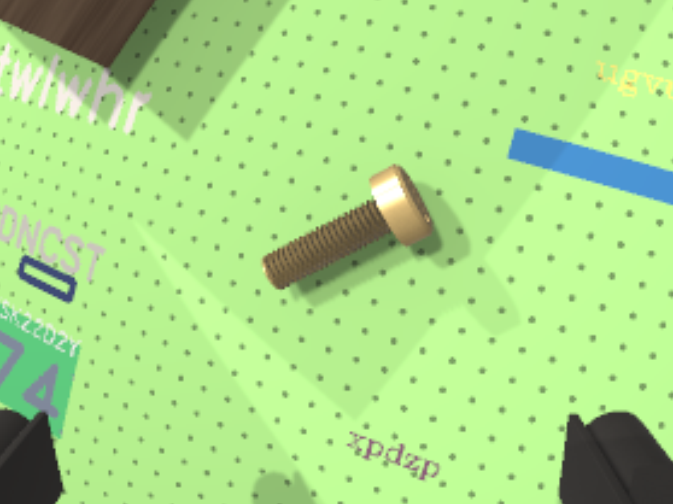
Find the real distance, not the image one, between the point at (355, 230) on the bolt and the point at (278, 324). 4.5 centimeters
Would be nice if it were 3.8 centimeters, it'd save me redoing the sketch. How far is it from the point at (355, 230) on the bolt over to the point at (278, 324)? 4.5 centimeters
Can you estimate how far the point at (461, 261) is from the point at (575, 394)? 5.2 centimeters
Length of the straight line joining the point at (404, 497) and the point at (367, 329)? 5.4 centimeters
